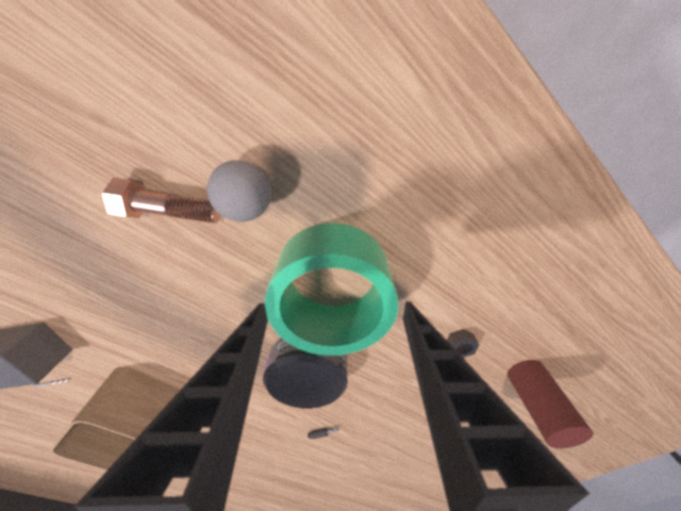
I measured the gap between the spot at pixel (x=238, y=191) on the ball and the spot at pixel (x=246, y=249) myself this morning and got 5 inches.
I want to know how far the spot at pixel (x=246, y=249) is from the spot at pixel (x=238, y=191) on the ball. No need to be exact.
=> 5 inches
